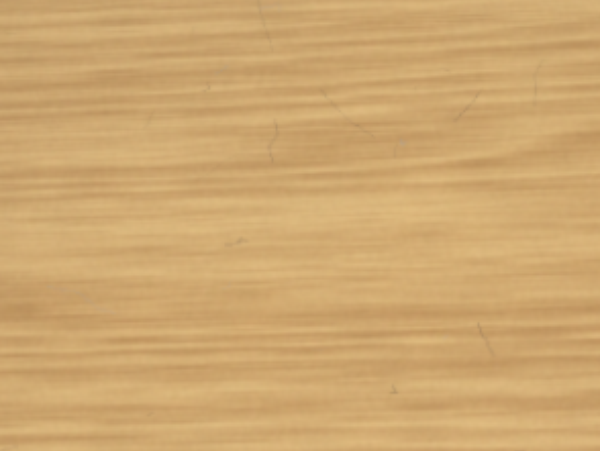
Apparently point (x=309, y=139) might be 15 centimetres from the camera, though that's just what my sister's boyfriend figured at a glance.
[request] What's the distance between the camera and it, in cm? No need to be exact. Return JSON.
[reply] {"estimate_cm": 31}
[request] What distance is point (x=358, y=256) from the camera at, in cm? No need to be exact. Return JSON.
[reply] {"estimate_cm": 28}
